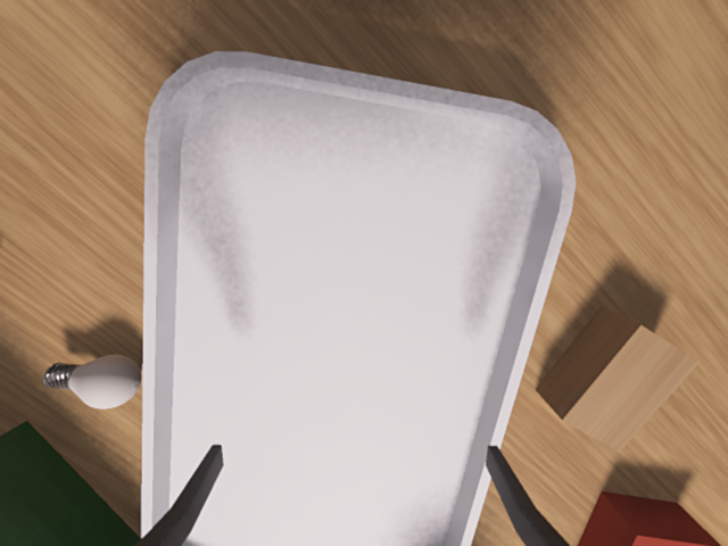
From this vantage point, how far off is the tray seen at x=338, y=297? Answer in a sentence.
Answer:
That's 6.6 inches.
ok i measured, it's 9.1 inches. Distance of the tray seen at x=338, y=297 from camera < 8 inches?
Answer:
No.
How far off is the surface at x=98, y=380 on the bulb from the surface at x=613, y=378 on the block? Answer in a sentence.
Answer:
I get 12.8 inches.
